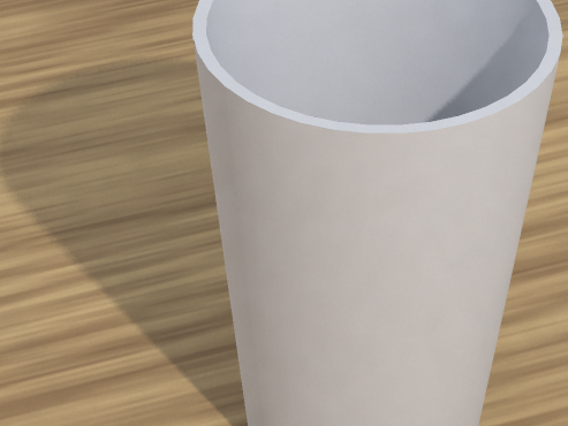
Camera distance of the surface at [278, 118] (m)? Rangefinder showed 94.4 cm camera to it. 0.944 m.
